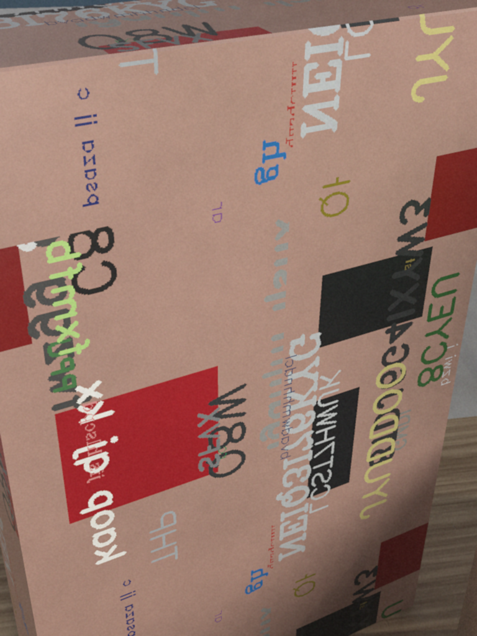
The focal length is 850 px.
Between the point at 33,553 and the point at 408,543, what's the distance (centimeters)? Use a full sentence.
Measured point to point, the point at 33,553 and the point at 408,543 are 18.8 centimetres apart.
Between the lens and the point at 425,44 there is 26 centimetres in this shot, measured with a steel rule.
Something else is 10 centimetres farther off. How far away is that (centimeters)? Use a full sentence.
Going by the figure you gave, it's 36 centimetres.
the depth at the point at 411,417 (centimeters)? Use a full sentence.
The depth of the point at 411,417 is 34.9 centimetres.
